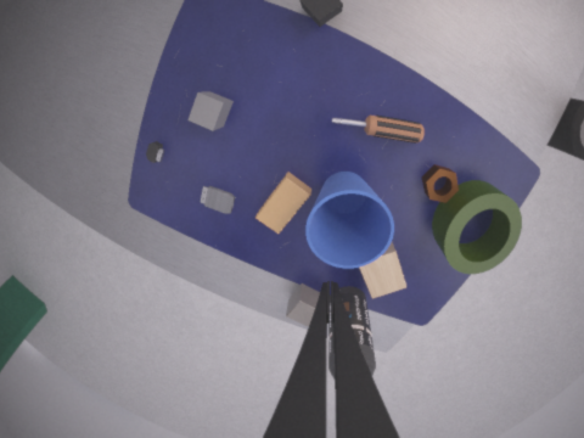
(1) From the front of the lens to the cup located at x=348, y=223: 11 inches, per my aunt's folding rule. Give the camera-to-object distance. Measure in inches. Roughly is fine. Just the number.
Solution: 11
